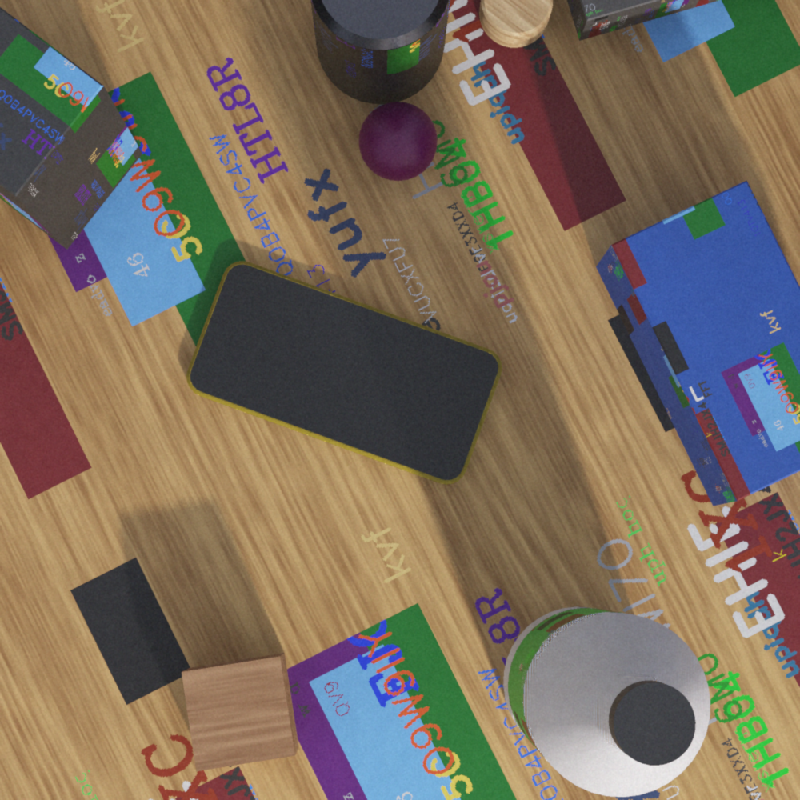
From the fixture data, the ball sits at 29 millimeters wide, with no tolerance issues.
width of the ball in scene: 29 millimeters
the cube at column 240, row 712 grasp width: 37 millimeters
